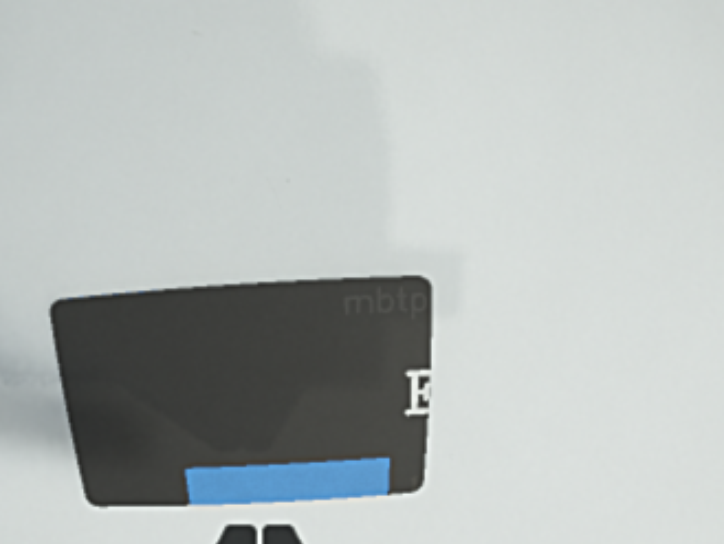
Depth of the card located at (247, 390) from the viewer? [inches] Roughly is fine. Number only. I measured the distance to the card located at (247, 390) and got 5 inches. 5
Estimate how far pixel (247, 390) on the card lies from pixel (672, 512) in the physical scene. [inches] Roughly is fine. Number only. 6
